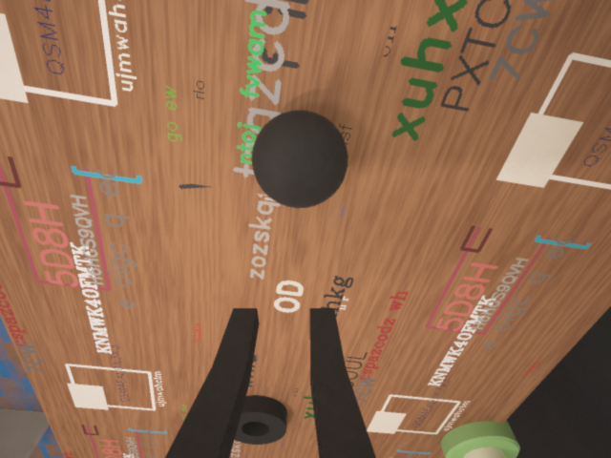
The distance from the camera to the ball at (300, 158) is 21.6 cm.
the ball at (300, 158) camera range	21.6 cm
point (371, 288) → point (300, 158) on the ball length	20.5 cm
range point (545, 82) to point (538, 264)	18.9 cm
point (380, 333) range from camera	40.9 cm
